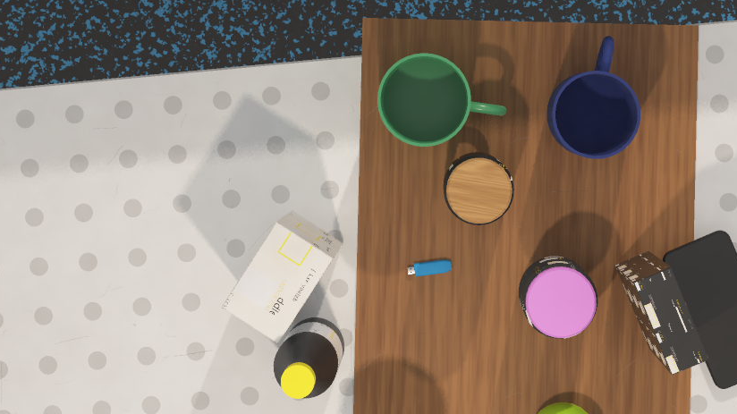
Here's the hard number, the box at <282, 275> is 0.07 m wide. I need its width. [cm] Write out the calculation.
Physical size = 7.0 cm (given)
So the width is 7.0 cm.
